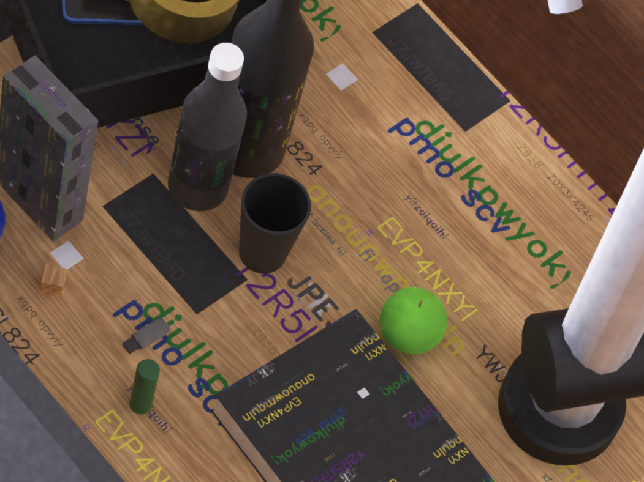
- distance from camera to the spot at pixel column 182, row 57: 8.4 ft
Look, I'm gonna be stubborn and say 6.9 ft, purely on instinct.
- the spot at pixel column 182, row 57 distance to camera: 8.4 ft
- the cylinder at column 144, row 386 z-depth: 7.6 ft
